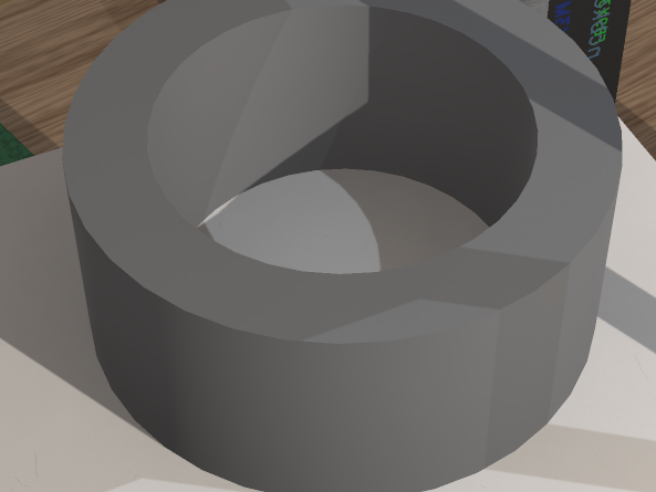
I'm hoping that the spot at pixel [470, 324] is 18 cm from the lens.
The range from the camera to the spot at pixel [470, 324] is 30 cm.
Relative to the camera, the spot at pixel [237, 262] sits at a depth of 31 cm.
